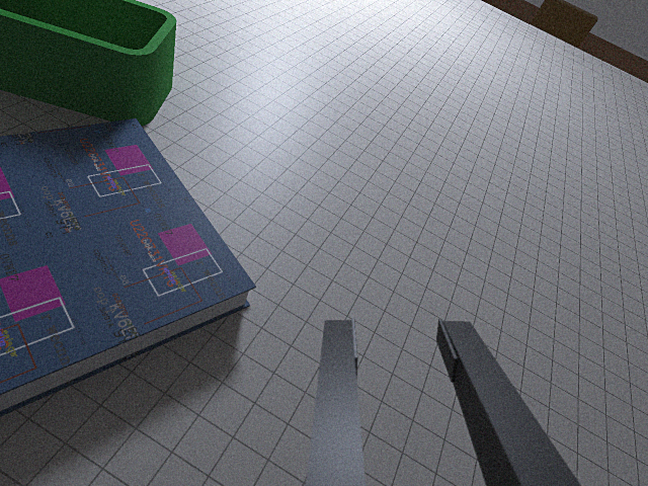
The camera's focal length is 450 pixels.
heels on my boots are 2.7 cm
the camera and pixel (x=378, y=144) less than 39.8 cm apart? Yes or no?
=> yes
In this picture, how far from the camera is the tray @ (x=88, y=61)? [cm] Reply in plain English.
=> The depth is 23.4 cm.
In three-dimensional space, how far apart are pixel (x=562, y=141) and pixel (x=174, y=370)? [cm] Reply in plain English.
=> Straight line: 41.8 cm.
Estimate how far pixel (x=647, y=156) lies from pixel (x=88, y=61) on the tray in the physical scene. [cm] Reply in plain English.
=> Just about 52.7 cm.
